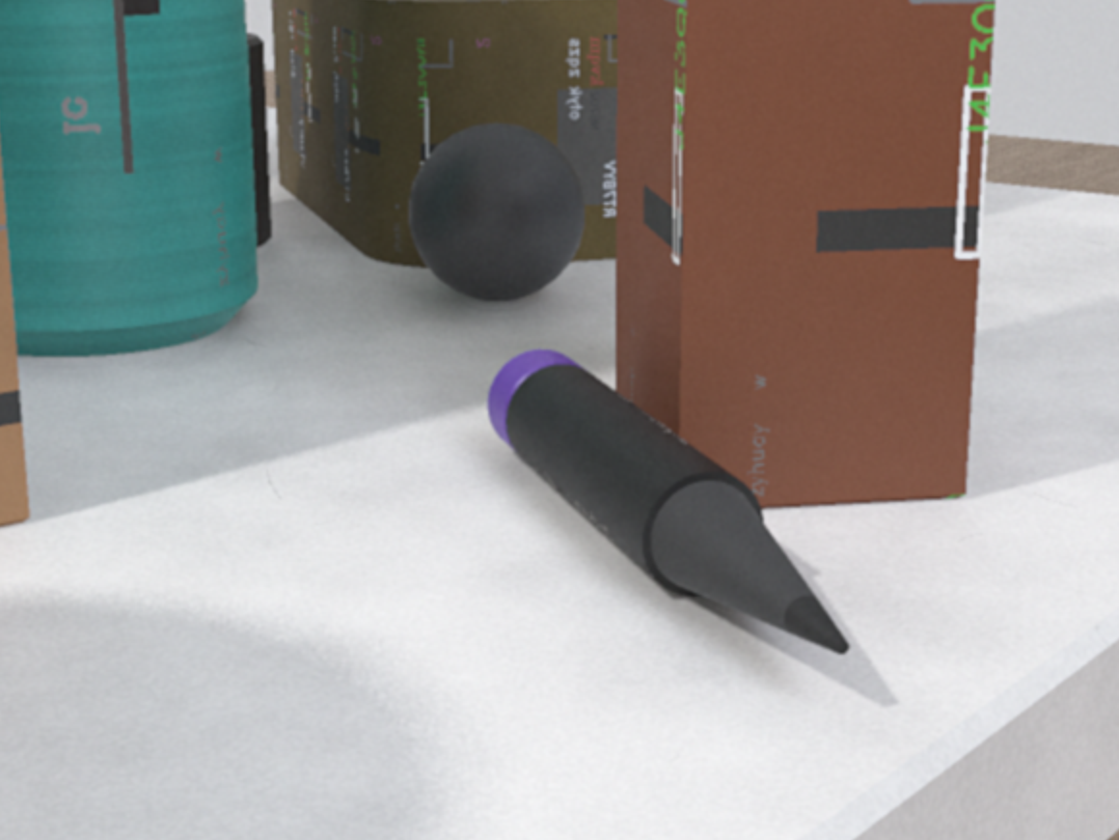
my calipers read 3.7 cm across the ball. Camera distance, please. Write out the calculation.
True span = 3.7 cm (from the question)
Opposite edges: (409, 212), (583, 212)
Span in pixels = 583 − 409 = 174 px
Focal length ≈ 2060 px
Distance = focal length × true span / span in pixels = 2060 × 3.7 / 174 = 43.8 cm
